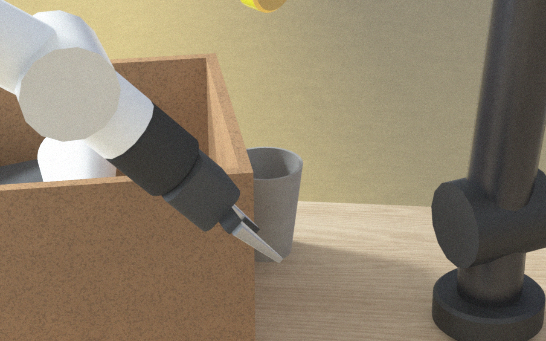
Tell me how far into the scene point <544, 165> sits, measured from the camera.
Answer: about 3320 millimetres
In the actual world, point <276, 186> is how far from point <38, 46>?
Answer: about 546 millimetres
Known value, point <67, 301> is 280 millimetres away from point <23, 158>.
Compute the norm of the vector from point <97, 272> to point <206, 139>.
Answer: about 305 millimetres
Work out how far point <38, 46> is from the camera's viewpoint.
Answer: about 984 millimetres
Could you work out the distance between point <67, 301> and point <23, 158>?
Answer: 280 millimetres
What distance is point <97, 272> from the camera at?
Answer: about 1263 millimetres
